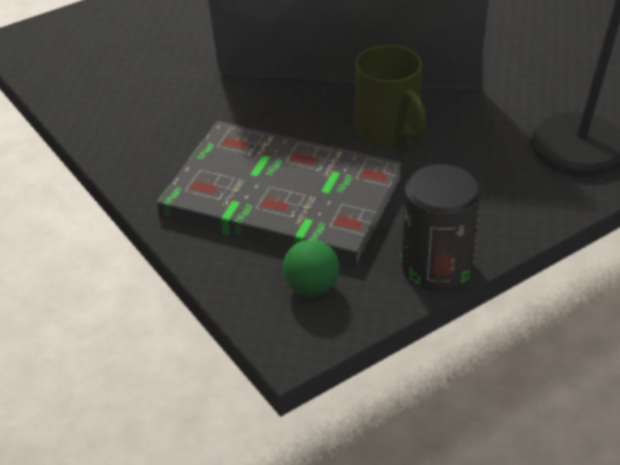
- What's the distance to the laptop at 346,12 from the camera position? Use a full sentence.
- The laptop at 346,12 sits 135.4 cm from the camera.
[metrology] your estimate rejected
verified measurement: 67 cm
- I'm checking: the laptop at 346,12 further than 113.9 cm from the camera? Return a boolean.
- false
